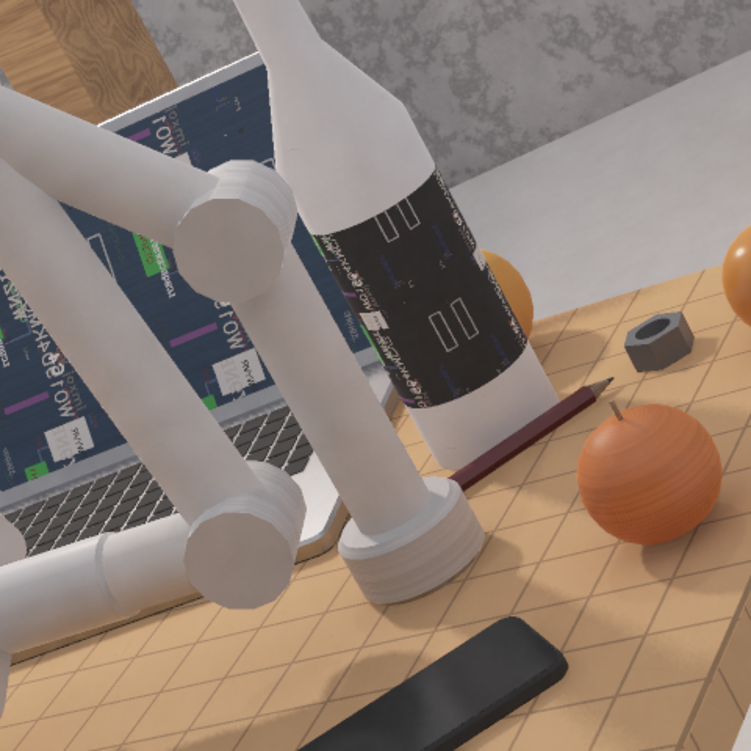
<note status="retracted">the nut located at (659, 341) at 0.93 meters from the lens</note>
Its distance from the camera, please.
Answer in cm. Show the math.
True span ≈ 3.6 cm
Endpoints: (629, 357), (689, 327)
Apparent span = √((689 − 629)² + (357 − 327)²) = 67 px
Focal length ≈ 2350 px
Depth = focal length × true span / apparent span = 2350 × 3.6 / 67 = 126.3 cm
